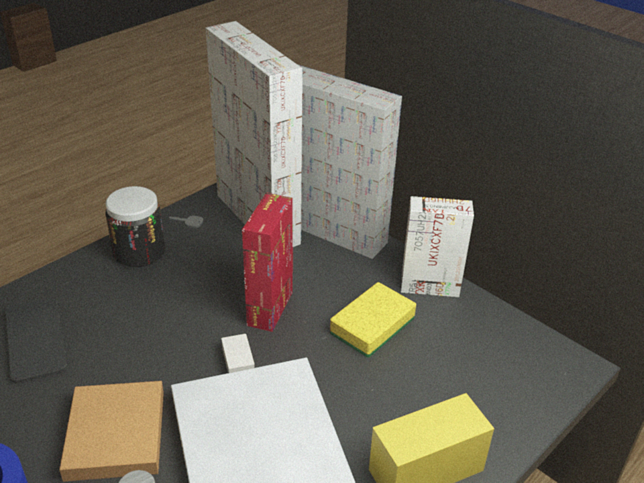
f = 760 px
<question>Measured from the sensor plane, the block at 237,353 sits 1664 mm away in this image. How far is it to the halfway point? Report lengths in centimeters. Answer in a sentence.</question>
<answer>That comes to 83.2 cm.</answer>
